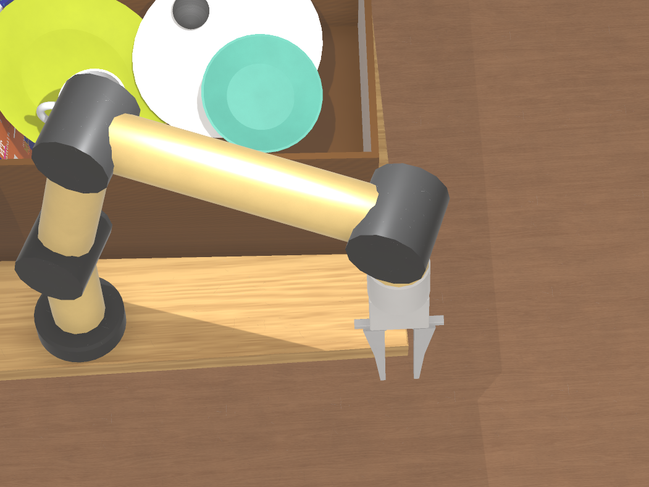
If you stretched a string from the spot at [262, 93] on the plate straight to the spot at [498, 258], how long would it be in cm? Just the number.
126

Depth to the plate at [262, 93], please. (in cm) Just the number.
226

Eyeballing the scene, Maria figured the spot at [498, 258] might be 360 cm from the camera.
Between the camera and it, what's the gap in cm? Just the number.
343

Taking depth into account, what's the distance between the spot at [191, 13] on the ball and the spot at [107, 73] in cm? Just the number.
20

